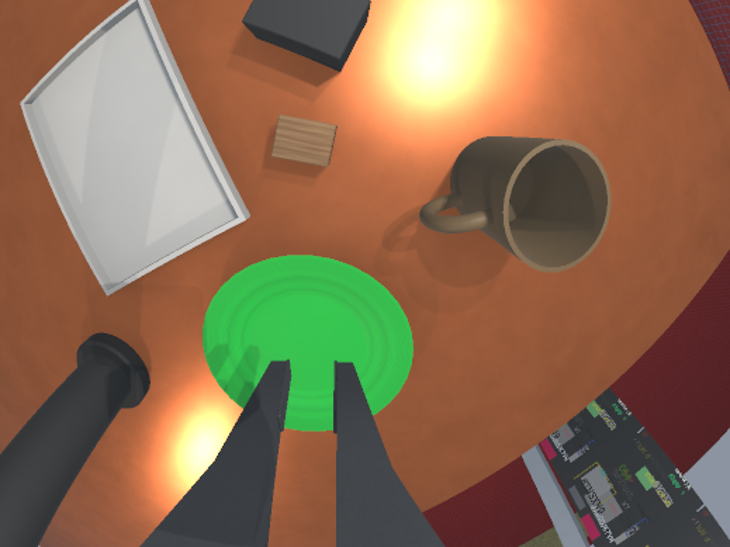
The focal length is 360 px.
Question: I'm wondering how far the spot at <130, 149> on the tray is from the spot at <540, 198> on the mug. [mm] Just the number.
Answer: 336

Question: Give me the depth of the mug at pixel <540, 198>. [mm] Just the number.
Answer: 258

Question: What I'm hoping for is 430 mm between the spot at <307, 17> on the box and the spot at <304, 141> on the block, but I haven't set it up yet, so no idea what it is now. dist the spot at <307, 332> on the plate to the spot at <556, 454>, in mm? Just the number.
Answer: 1009

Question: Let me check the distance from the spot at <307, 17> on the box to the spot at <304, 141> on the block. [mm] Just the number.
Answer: 83

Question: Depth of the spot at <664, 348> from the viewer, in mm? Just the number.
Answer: 1587

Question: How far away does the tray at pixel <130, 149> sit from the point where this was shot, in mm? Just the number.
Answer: 241

